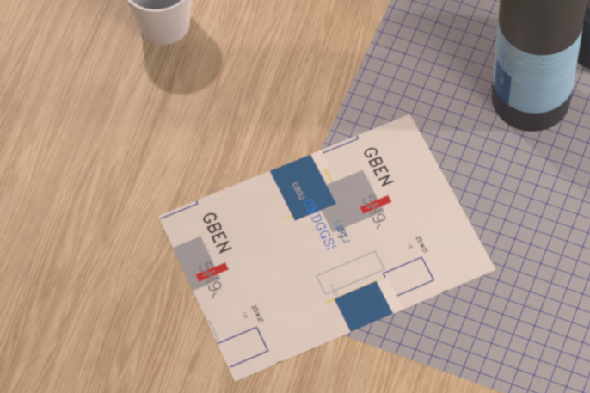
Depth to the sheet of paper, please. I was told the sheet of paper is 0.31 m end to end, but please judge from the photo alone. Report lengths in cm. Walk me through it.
Real size ~ 29.5 cm
Endpoints: (197, 298), (451, 189)
Apparent size = sqrt((451 - 197)**2 + (298 - 189)**2) = 276 px
Focal length ~ 1950 px
Depth = focal length * real size / apparent size = 1950 * 29.5 / 276 = 208.4 cm
